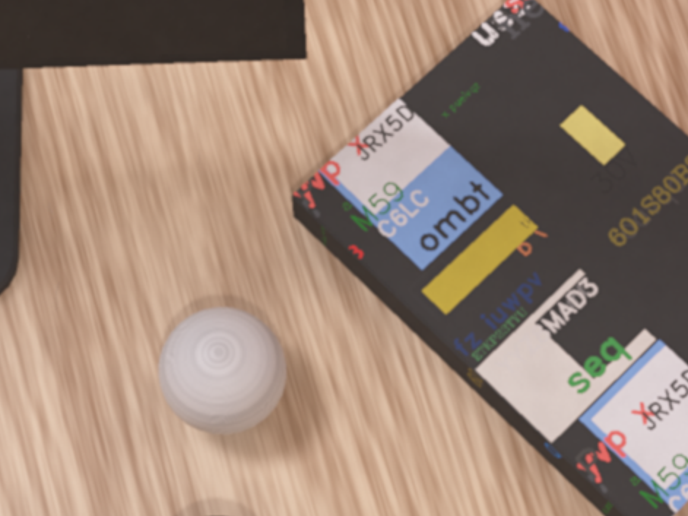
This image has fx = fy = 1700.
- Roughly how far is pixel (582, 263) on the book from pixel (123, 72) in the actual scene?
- approx. 26.5 centimetres
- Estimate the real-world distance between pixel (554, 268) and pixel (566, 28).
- approx. 13.2 centimetres
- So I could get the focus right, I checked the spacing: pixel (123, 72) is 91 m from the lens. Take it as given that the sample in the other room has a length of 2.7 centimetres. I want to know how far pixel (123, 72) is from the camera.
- 91 m can't be right. It looks like about 91 centimetres.
